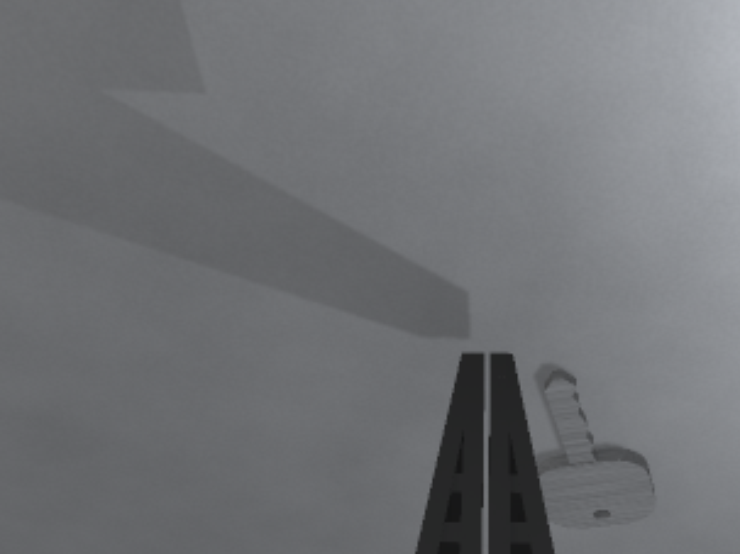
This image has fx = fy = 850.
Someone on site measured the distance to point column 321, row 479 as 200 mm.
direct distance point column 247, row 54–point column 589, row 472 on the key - 113 mm.
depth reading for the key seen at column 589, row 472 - 180 mm.
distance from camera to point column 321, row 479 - 200 mm.
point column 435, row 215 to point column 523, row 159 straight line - 19 mm.
